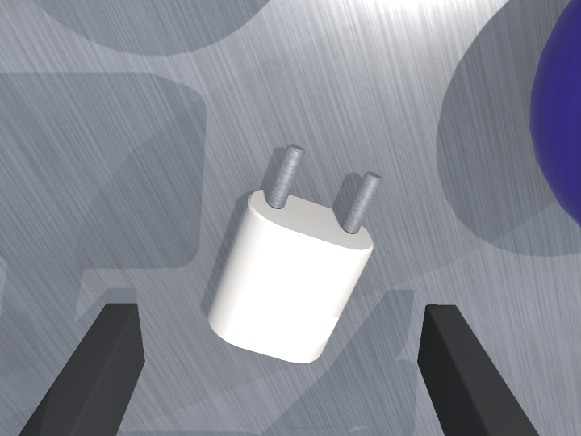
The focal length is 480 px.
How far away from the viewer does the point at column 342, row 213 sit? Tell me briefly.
Looks like 4.9in.

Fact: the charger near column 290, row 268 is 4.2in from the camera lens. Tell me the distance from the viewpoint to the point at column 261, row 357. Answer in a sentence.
That's 5.7in.

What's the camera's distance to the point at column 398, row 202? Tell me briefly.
4.9in from the camera.

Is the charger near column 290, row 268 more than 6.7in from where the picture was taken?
No.

